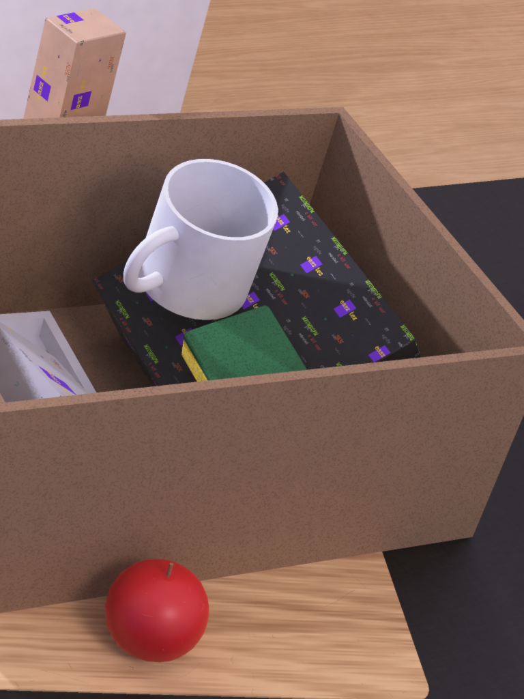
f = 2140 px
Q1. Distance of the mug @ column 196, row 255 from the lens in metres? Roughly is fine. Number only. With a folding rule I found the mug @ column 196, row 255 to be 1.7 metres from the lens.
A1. 1.7

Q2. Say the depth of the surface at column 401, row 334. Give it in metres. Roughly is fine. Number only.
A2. 1.7

